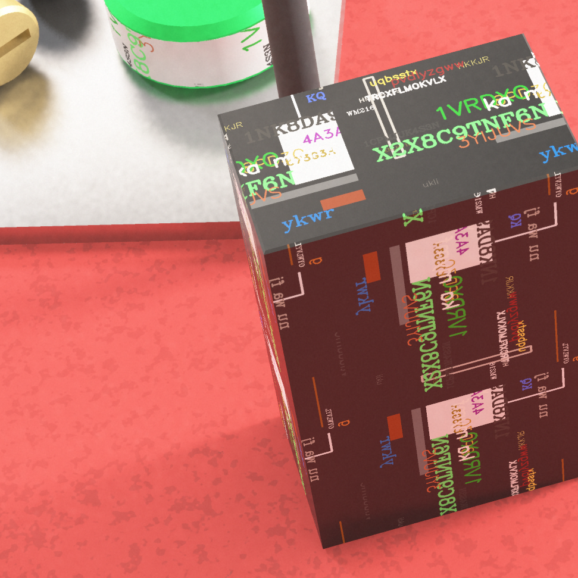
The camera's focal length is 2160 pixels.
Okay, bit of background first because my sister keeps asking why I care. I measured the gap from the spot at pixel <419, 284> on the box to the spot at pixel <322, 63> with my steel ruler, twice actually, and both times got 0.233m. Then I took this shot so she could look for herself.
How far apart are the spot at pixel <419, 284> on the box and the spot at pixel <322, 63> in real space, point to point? 0.233m
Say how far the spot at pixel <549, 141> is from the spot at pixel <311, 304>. about 0.08m
